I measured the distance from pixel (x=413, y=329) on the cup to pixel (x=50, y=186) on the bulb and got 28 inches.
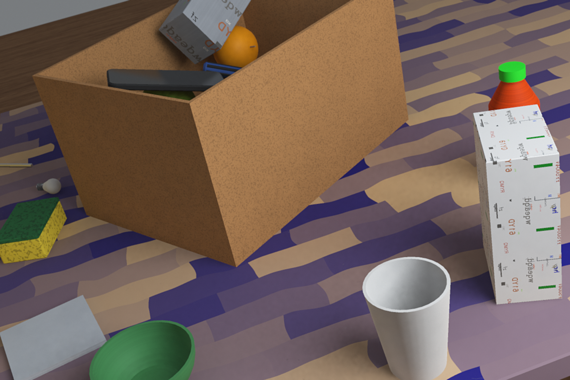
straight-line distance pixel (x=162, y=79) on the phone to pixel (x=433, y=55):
23 inches.
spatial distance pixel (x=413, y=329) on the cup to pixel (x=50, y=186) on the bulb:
28 inches.
